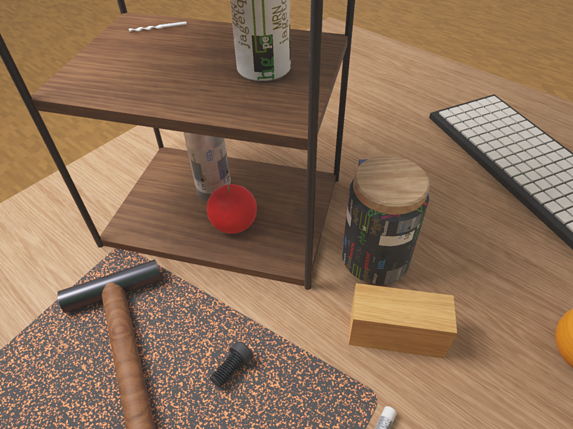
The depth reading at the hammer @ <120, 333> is 18.8 in.
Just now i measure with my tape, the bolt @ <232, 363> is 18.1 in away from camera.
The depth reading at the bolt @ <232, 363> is 18.1 in.
